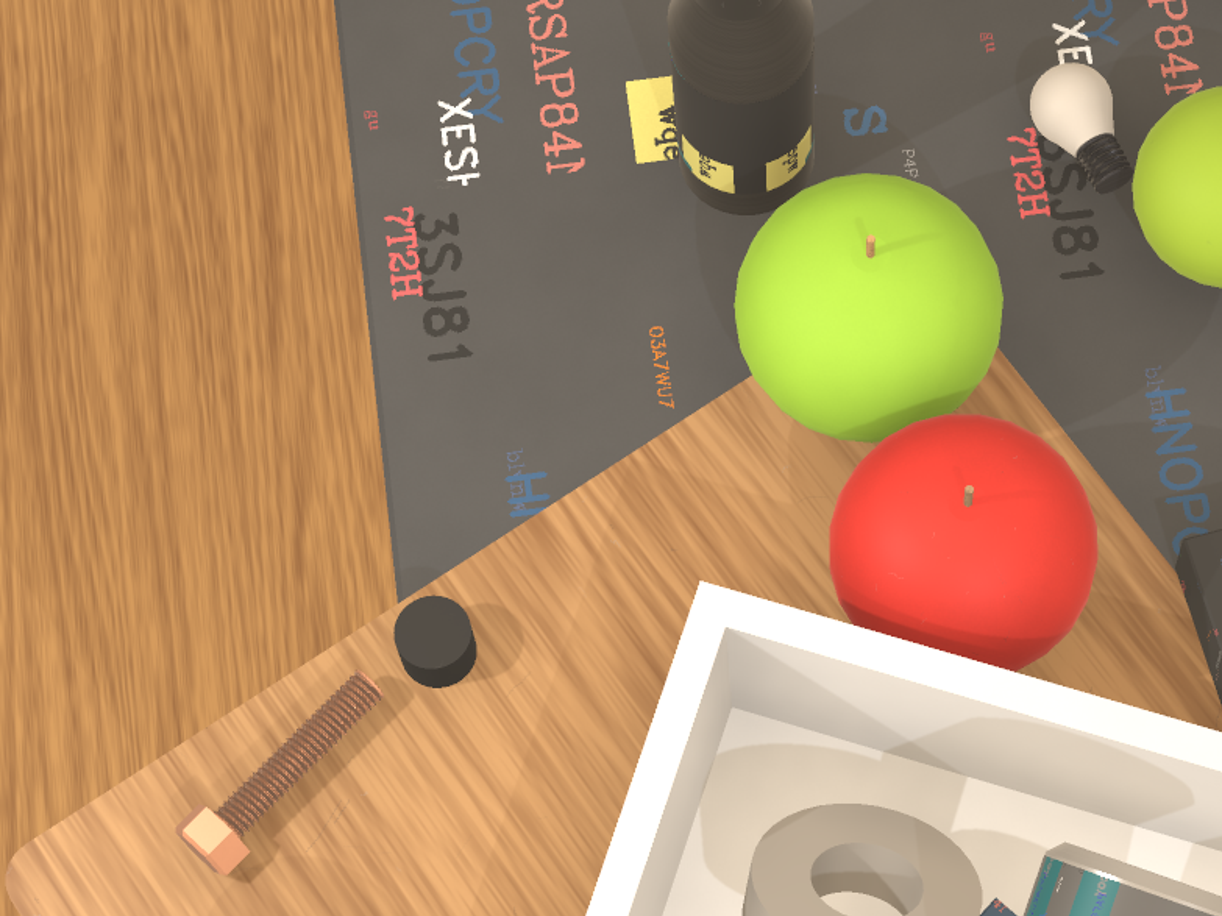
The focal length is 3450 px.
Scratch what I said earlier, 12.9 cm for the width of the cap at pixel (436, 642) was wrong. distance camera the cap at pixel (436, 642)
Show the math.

True size ≈ 2.3 cm
Opposite edges: (398, 652), (471, 631)
Size in pixels = √((471 − 398)² + (652 − 631)²) = 76 px
Distance from the camera = focal length × true size ÷ size in pixels = 3450 × 2.3 ÷ 76 = 104.4 cm
